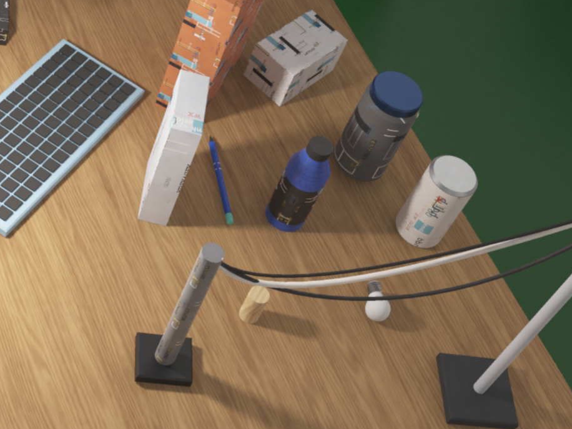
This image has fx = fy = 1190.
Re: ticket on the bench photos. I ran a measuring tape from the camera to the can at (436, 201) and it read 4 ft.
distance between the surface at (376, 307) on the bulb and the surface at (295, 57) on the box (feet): 1
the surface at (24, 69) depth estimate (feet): 4
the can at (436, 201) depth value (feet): 4
